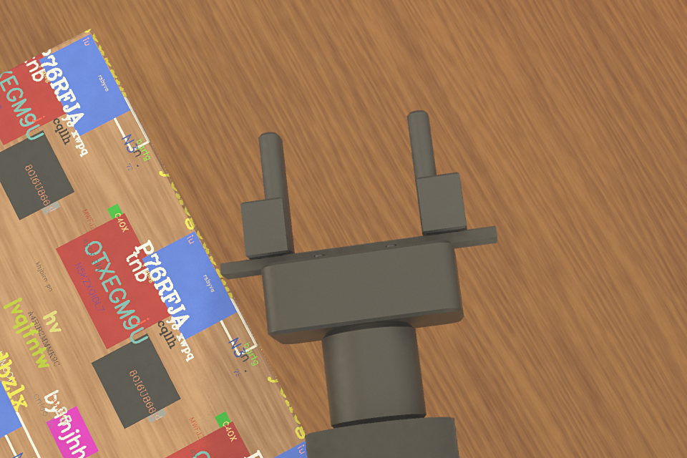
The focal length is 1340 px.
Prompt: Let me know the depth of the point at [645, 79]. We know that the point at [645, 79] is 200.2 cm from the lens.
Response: 200.2 cm.

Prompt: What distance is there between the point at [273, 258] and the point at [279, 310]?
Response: About 3.4 cm.

